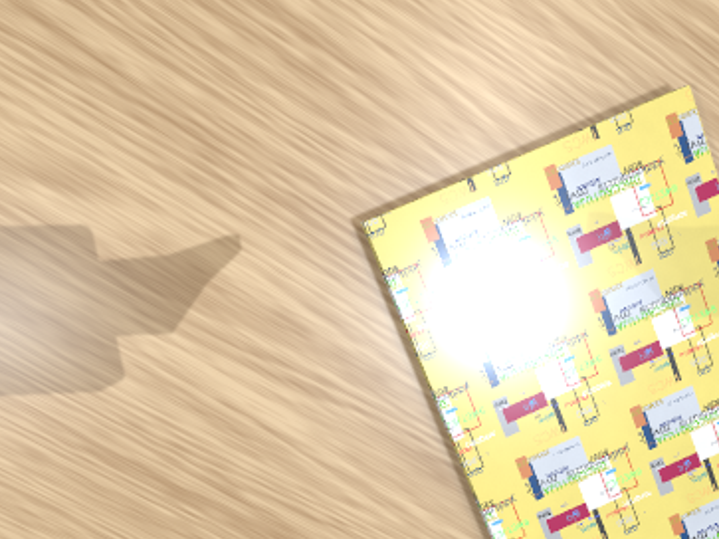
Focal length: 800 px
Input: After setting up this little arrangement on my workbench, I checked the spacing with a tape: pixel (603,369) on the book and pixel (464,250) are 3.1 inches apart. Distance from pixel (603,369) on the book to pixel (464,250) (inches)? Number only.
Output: 3.1
